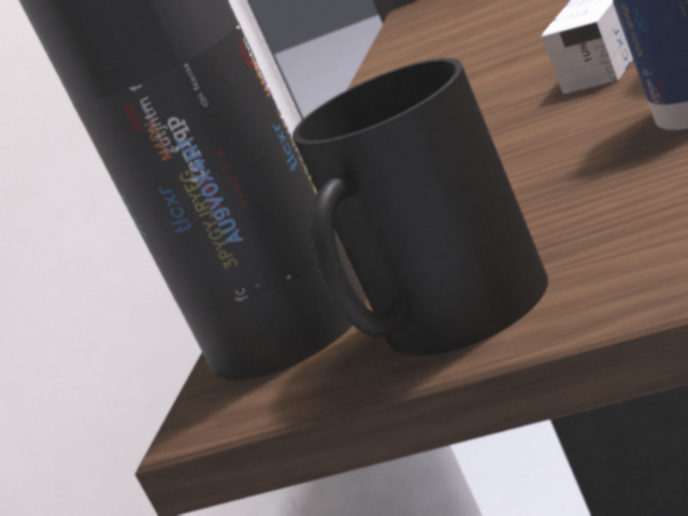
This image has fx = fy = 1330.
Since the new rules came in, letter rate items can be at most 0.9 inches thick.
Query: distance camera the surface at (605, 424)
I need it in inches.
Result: 56.9
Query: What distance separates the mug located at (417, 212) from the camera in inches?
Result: 22.2
